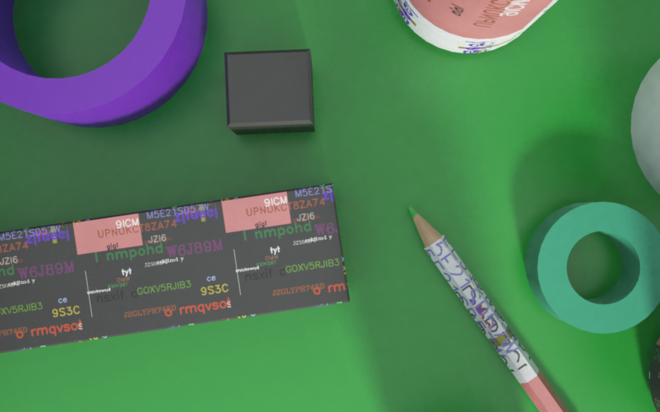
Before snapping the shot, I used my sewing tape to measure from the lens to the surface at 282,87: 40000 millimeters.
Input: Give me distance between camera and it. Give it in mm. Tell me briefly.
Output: 40000 millimeters can't be right. It looks like about 294 millimeters.
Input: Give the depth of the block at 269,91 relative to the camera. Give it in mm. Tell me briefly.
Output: It's 294 millimeters away.
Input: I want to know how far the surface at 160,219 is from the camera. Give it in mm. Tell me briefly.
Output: 289 millimeters from the camera.
